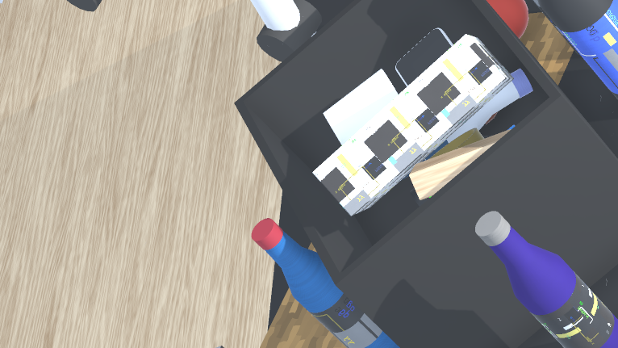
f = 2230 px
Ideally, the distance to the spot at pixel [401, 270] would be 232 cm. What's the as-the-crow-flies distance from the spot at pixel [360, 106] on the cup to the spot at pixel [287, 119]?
14 cm
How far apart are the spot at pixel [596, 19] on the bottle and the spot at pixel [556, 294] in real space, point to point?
35 cm
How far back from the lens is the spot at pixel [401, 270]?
229 cm
